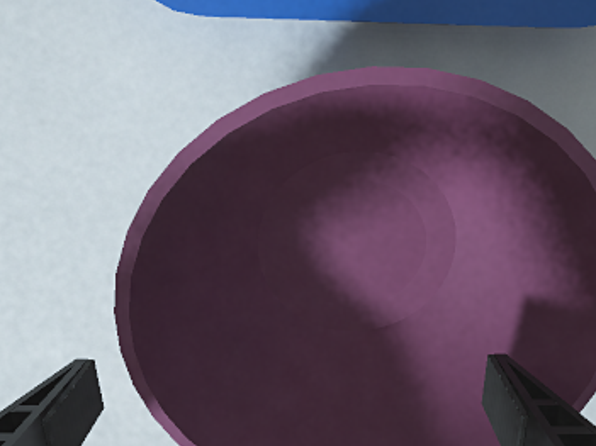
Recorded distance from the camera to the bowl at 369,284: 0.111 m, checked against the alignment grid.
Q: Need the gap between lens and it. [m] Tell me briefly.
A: 0.111 metres from the camera.
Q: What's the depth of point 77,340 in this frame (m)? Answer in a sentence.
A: It's 0.122 metres away.
